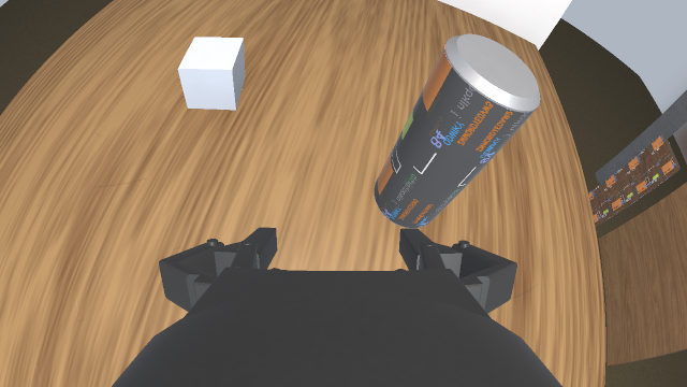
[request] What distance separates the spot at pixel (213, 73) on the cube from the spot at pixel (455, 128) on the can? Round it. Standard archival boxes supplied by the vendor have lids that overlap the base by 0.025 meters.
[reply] Roughly 0.18 meters.
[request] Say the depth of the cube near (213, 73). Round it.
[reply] Roughly 0.21 meters.
